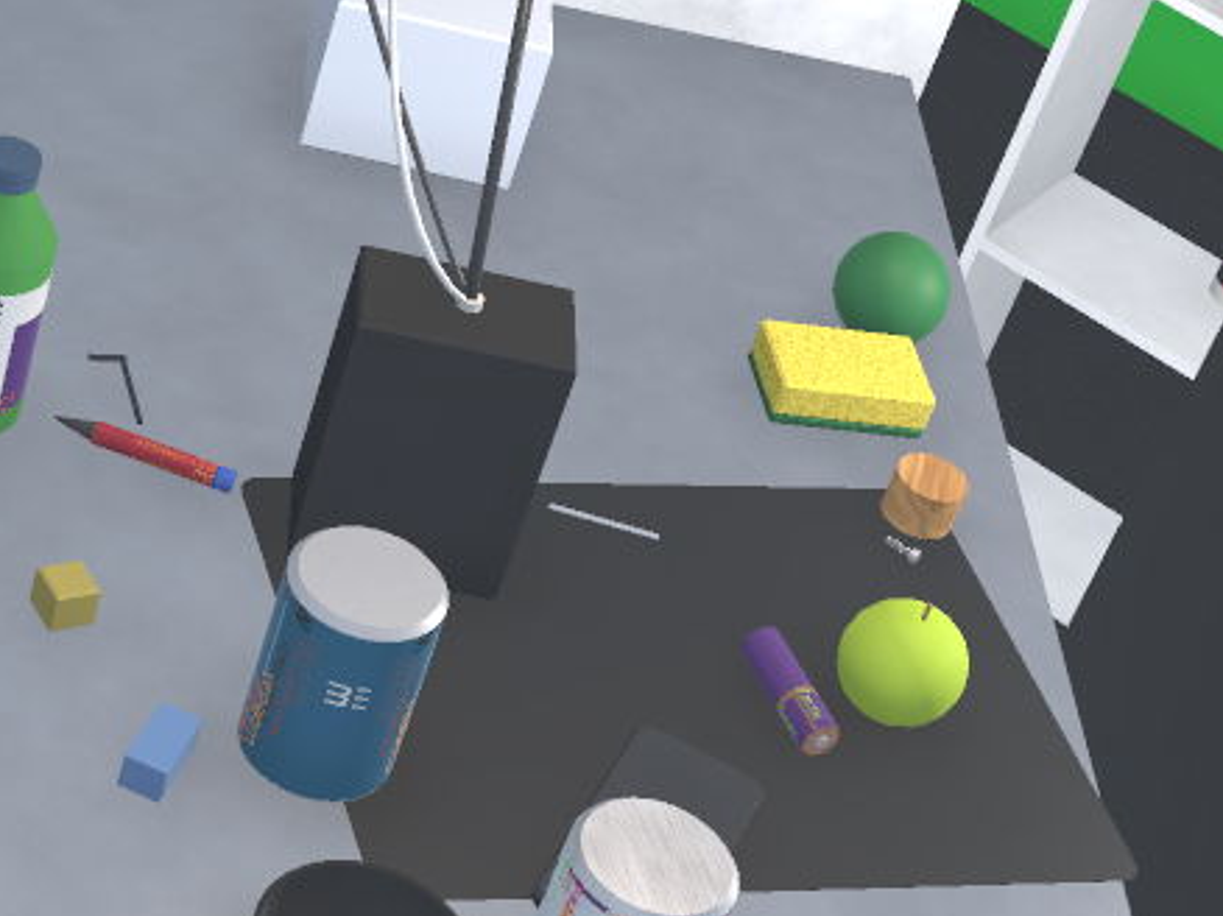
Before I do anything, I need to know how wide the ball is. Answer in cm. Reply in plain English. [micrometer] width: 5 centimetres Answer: The ball has a width of 5 centimetres.
